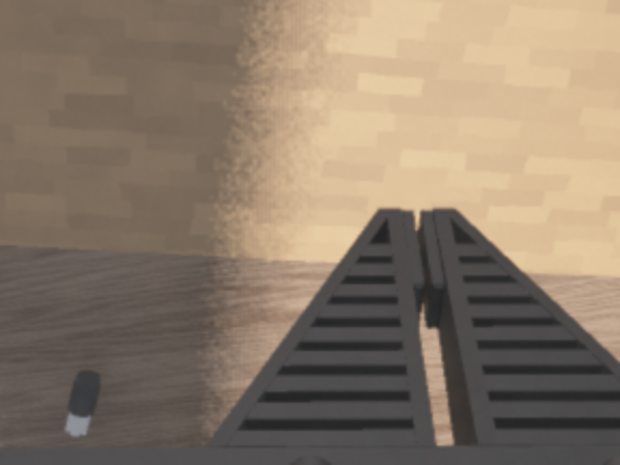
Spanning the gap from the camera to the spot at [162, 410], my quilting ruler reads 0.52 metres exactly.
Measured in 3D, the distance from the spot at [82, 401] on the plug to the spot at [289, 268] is 0.14 metres.
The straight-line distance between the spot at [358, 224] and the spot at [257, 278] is 0.062 metres.
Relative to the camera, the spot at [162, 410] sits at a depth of 0.52 metres.
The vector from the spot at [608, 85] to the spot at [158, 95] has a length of 0.215 metres.
